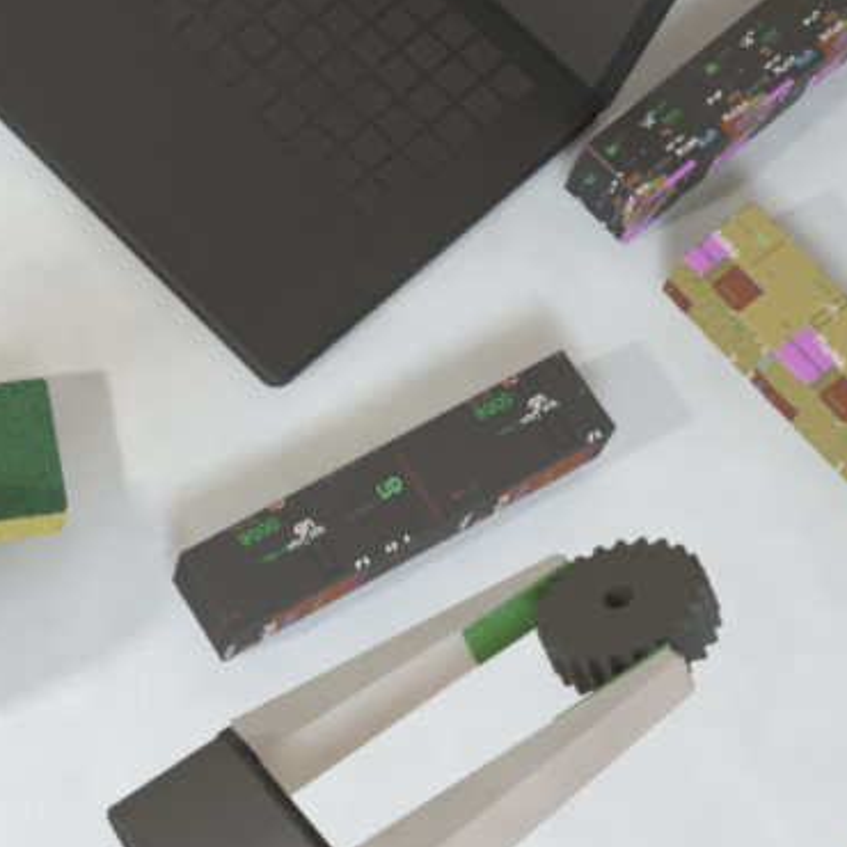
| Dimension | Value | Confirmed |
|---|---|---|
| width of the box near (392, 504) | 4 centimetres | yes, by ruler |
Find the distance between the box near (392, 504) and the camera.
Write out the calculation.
Actual size = 4.0 cm (from the question)
Endpoints: (367, 453), (420, 552)
Apparent size = sqrt((420 - 367)**2 + (552 - 453)**2) = 112 px
Focal length ~ 2770 px
Depth = focal length * actual size / apparent size = 2770 * 4.0 / 112 = 98.9 cm
